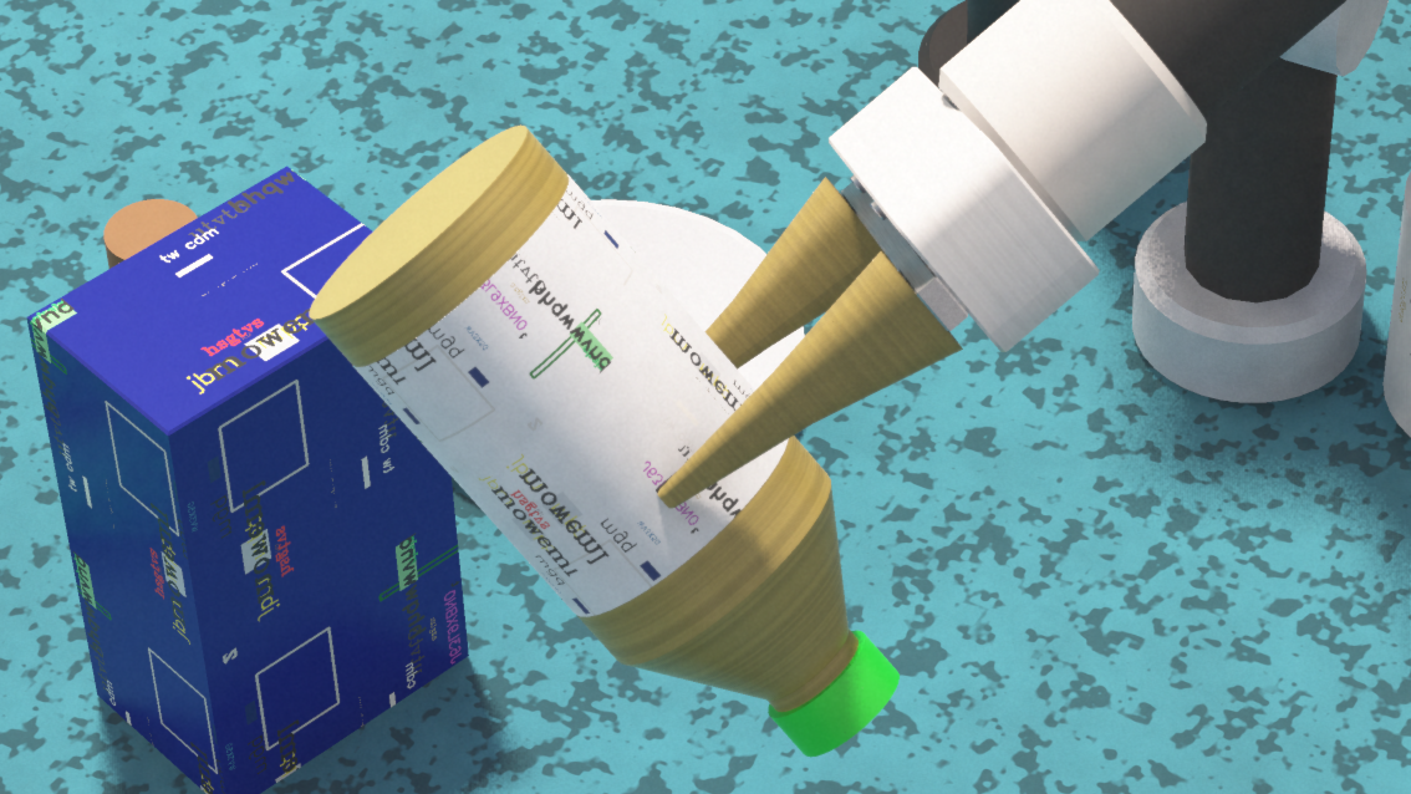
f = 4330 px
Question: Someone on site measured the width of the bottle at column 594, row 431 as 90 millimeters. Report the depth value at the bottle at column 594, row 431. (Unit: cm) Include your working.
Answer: Physical span = 9.0 cm (given)
Edges: (527, 559), (739, 372)
Apparent span = √((739 - 527)² + (559 - 372)²) = 283 px
Distance from the camera = focal length · physical span / apparent span = 4330 · 9.0 / 283 = 137.7 cm
